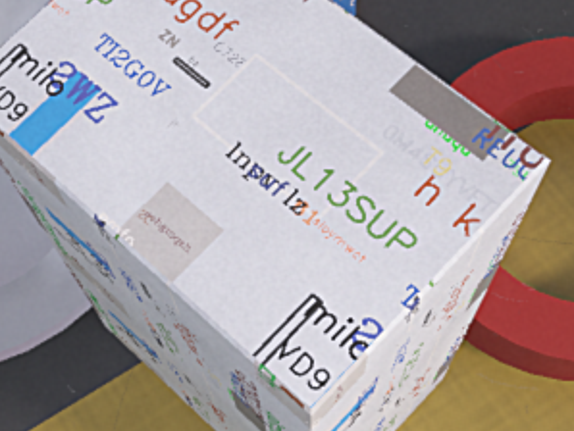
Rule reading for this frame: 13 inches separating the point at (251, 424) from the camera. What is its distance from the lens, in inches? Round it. 13 inches.
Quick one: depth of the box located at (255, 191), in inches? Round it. Approximately 10 inches.
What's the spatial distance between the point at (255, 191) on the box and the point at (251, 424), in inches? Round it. Approximately 4 inches.
